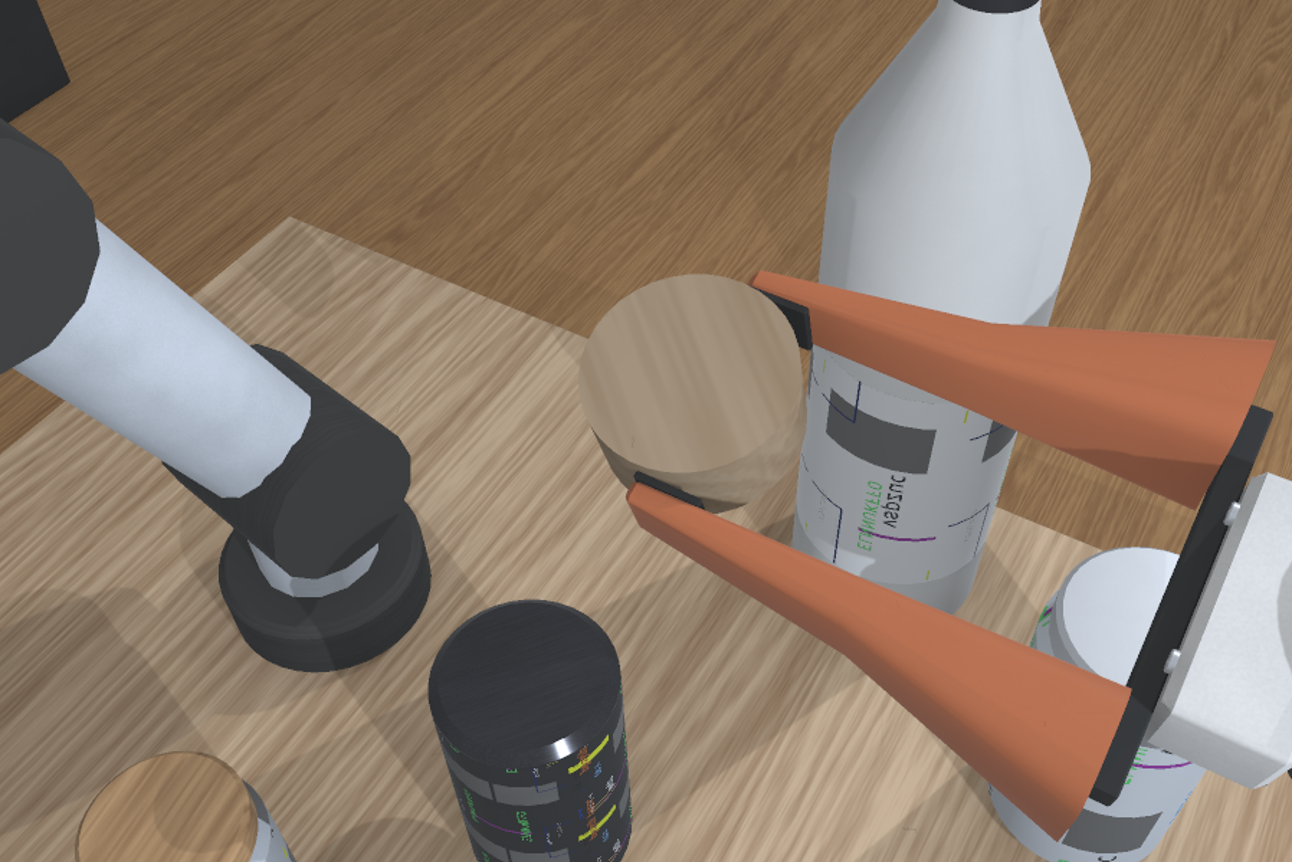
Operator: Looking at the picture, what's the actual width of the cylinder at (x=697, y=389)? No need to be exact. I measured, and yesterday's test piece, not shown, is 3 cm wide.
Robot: ~5 cm
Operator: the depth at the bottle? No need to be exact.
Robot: ~41 cm
